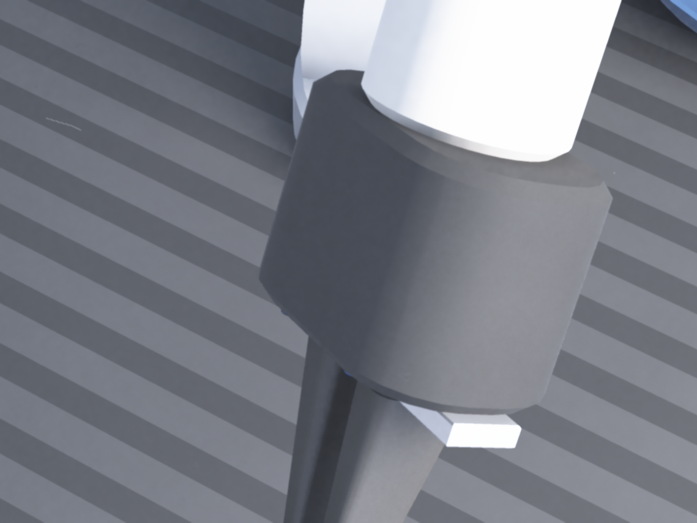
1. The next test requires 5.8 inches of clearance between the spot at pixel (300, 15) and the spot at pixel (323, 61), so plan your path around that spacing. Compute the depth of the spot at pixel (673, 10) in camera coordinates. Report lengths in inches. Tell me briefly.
Roughly 31.7 inches from the viewpoint.
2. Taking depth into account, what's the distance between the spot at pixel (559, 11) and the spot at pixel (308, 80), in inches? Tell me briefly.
Approximately 15.3 inches.
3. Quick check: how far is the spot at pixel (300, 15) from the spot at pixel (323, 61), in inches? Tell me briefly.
Looks like 5.3 inches.
